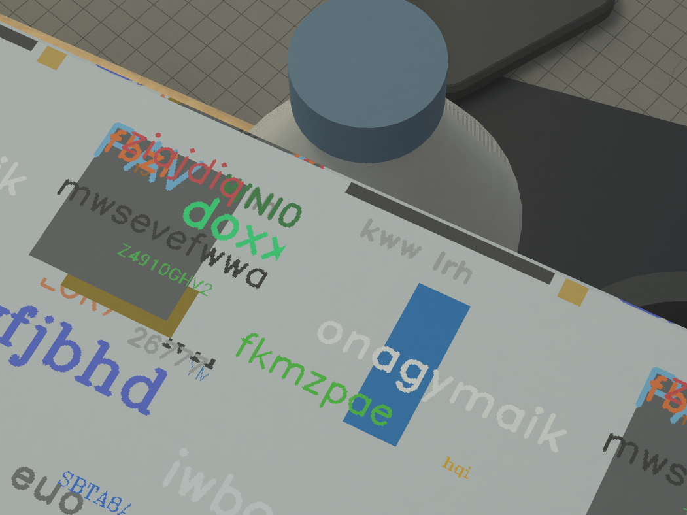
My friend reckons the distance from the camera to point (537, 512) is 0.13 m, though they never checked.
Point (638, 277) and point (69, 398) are 0.319 m apart.
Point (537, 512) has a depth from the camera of 0.181 m.
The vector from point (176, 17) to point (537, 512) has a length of 0.4 m.
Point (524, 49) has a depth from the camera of 0.539 m.
